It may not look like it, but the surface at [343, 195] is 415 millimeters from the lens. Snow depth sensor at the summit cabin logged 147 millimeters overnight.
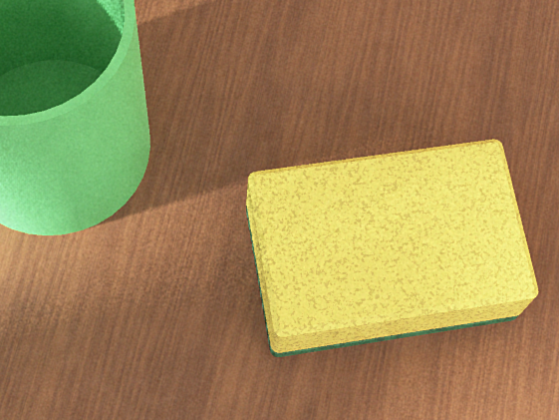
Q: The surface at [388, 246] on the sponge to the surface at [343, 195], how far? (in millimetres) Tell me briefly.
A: Straight line: 24 millimeters.
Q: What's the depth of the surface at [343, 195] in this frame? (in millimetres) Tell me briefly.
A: 415 millimeters, going by the figure you gave.
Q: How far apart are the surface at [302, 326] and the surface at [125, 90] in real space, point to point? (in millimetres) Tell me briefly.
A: Straight line: 97 millimeters.
